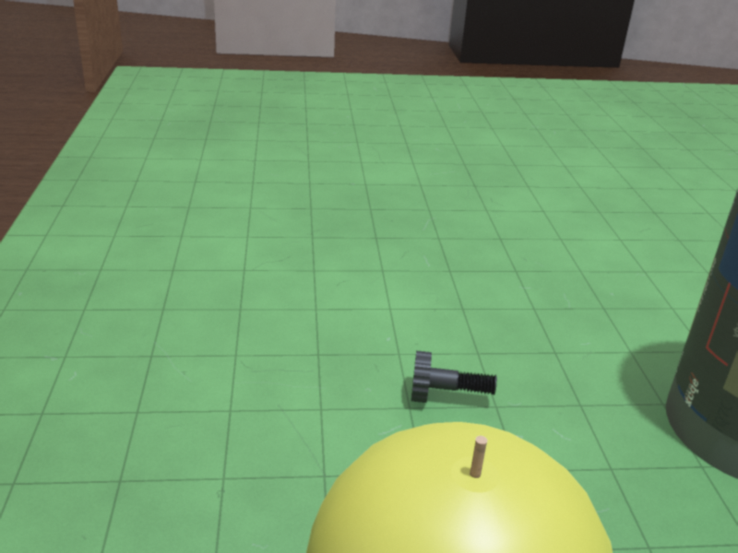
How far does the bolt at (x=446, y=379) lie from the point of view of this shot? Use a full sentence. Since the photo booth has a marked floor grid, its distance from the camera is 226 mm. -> The range from the camera to the bolt at (x=446, y=379) is 226 mm.
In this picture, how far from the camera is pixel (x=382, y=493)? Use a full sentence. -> Measured from the camera, pixel (x=382, y=493) is 133 mm away.
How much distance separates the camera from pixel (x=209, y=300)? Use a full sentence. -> Along the camera's viewing axis, pixel (x=209, y=300) is 272 mm out.
